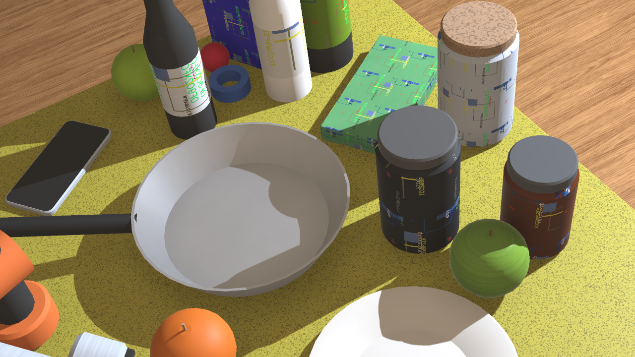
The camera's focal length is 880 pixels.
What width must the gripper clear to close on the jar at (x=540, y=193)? 0.07 m wide.
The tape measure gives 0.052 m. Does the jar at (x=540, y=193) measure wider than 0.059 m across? nope
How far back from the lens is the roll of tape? 0.829 m.
